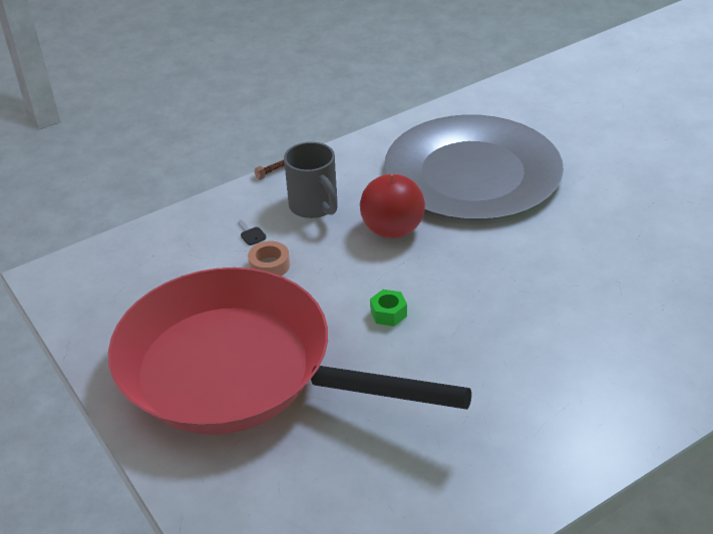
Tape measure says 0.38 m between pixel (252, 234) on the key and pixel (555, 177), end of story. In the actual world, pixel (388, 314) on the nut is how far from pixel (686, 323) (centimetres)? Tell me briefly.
It comes to 31.7 centimeters.
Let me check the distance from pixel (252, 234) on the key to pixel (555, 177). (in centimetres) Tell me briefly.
38 centimeters
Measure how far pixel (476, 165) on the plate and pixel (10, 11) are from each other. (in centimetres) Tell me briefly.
It comes to 152.4 centimeters.
